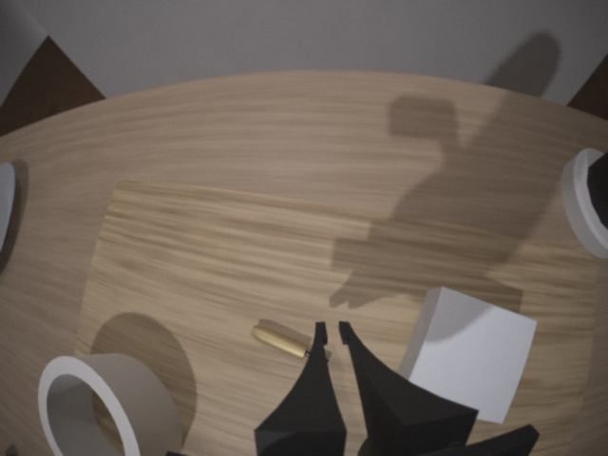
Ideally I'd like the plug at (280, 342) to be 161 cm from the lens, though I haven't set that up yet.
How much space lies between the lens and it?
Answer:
~15.2 cm.
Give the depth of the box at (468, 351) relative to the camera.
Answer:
~12.1 cm.
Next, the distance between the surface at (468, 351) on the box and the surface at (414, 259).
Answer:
~6.4 cm.
